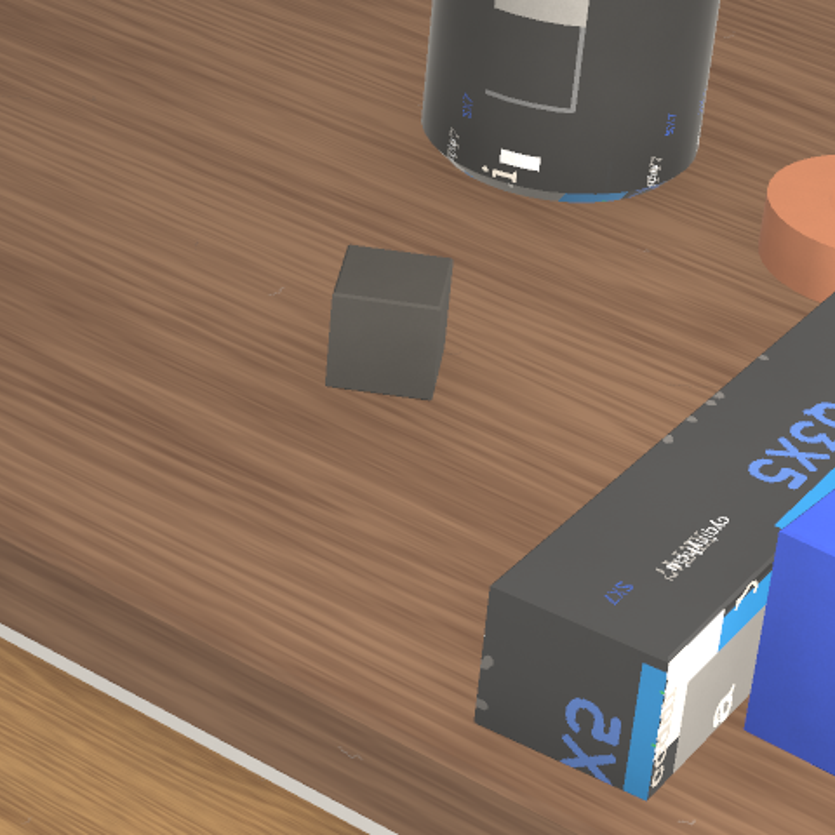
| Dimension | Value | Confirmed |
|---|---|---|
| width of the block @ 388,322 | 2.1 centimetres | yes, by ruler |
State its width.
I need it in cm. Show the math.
Actual size ≈ 2.1 cm (as stated)
There's nothing to calculate: the width is 2.1 cm.
